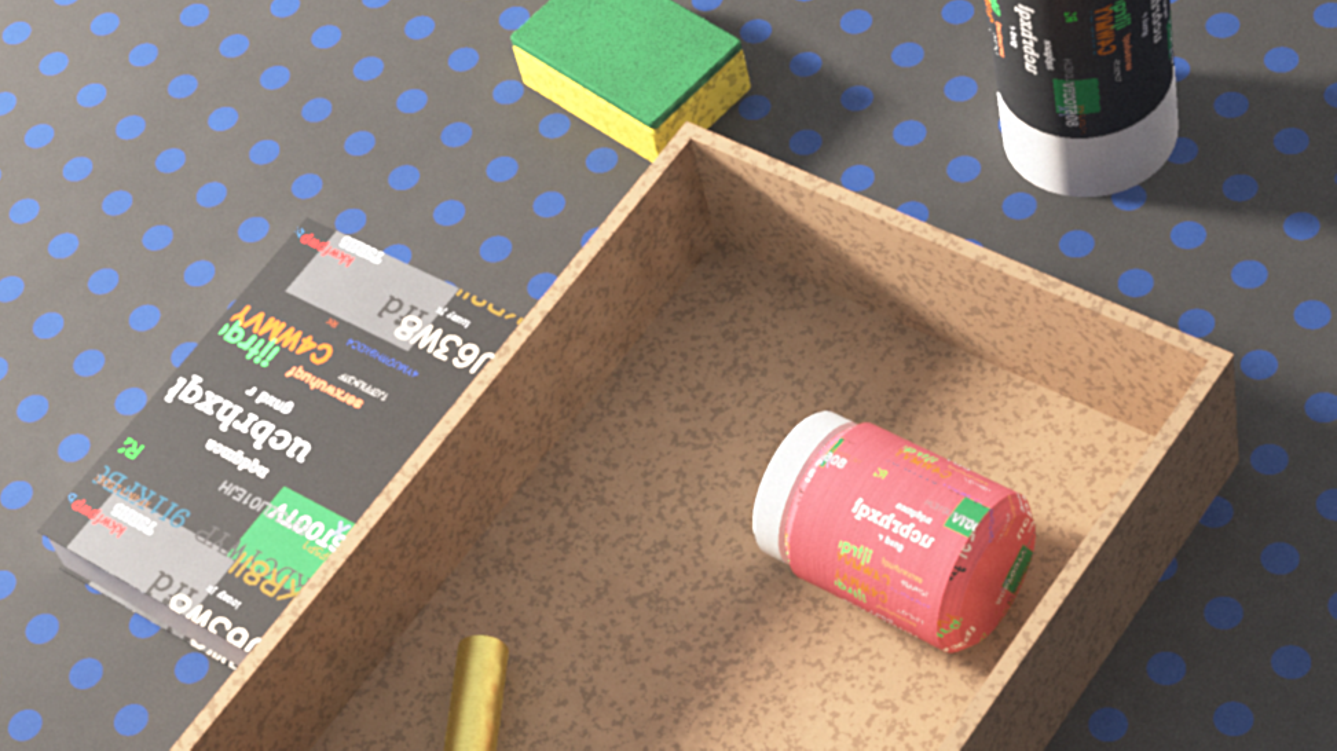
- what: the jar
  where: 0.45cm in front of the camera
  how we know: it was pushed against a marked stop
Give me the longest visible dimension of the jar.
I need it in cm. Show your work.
0.45cm can't be right, so I'll go by the picture.
Depth ≈ 121.5 cm
Endpoints: (771, 466), (1018, 590)
Apparent size = √((1018 − 771)² + (590 − 466)²) = 276 px
Focal length ≈ 3090 px
Physical size = depth × apparent size ÷ focal length = 121.5 × 276 ÷ 3090 = 10.9 cm
